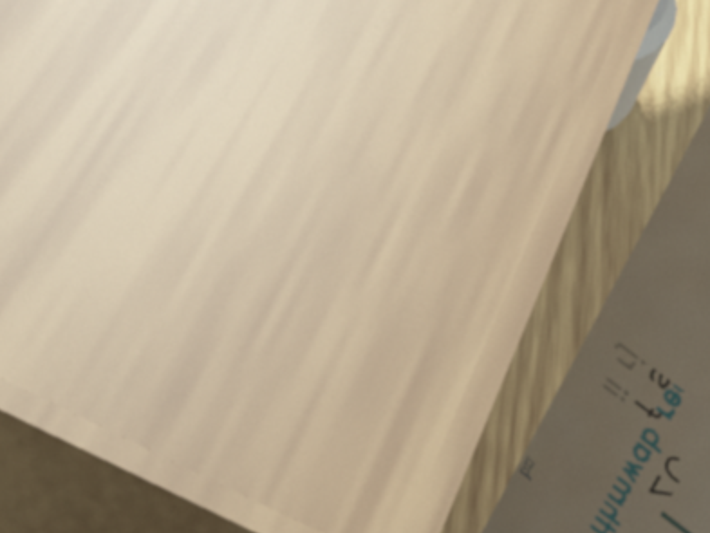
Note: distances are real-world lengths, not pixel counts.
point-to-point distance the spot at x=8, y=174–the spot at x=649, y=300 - 236 millimetres
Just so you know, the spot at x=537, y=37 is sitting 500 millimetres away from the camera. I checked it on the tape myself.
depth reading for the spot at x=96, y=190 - 437 millimetres
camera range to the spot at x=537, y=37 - 500 millimetres
